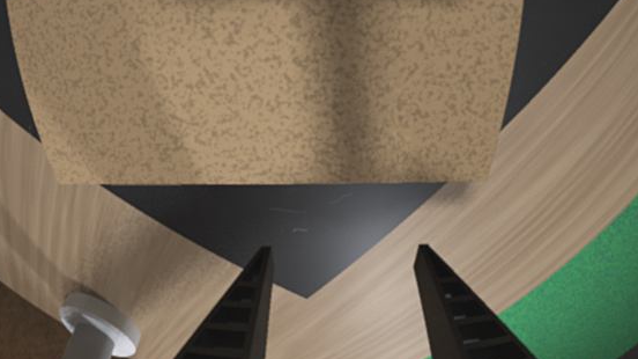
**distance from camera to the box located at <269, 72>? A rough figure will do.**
Maybe 7 centimetres.

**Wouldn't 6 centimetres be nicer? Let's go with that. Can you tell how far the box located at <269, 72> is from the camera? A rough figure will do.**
Estimated at 7 centimetres.

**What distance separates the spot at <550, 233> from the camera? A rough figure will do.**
Maybe 20 centimetres.

